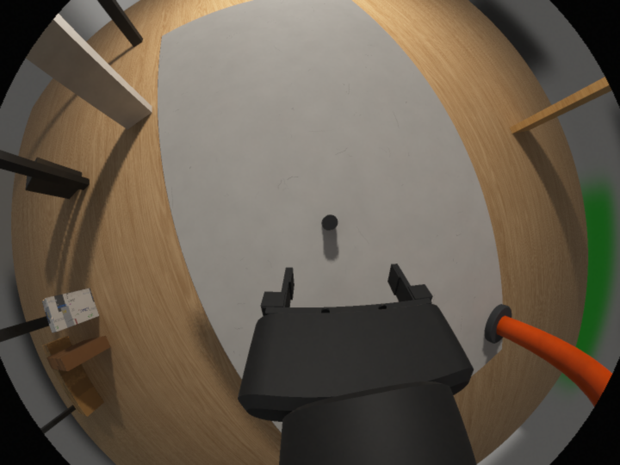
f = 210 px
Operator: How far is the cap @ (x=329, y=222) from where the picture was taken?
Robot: about 0.271 meters
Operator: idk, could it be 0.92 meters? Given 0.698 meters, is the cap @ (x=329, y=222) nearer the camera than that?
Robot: yes
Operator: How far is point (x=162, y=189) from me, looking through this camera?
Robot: about 0.867 meters
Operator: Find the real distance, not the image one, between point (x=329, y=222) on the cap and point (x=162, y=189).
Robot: about 1.008 meters
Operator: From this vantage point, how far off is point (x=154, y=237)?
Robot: about 0.857 meters
